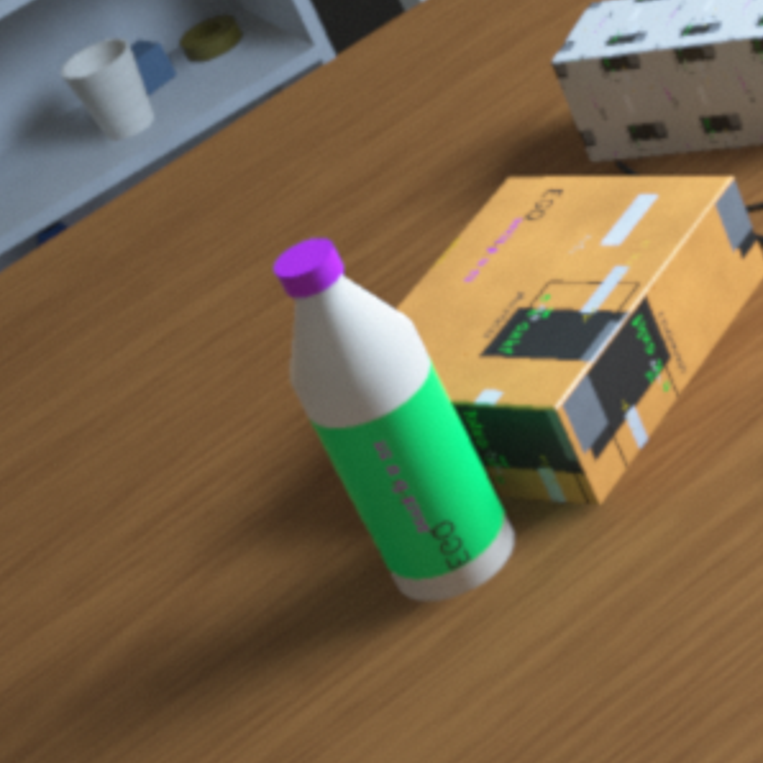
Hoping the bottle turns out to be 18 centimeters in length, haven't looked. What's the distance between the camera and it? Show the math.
Real size ≈ 20.0 cm
Endpoints: (297, 244), (470, 590)
Size in pixels = √((470 − 297)² + (590 − 244)²) = 387 px
Focal length ≈ 2450 px
Distance from the camera = focal length × real size / size in pixels = 2450 × 20.0 / 387 = 126.6 cm
